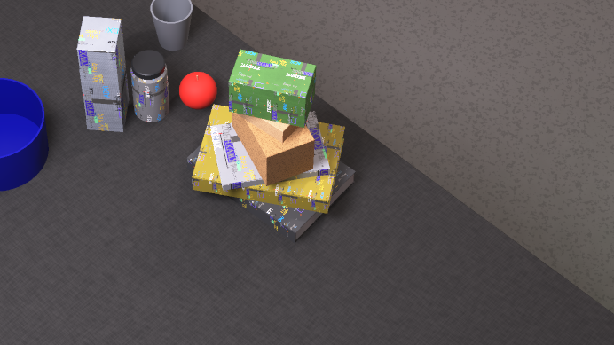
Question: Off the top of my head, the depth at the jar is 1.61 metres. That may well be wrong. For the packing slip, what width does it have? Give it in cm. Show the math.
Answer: Depth ≈ 266.8 cm
Endpoints: (132, 87), (167, 84)
Apparent size = √((167 − 132)² + (87 − 84)²) = 35 px
Focal length ≈ 1590 px
Real size = depth × apparent size ÷ focal length = 266.8 × 35 ÷ 1590 = 5.9 cm
